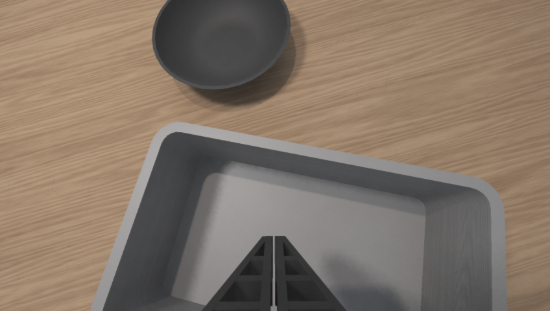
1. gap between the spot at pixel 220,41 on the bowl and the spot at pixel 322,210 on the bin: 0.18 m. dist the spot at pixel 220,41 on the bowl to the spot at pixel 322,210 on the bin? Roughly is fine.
0.18 m
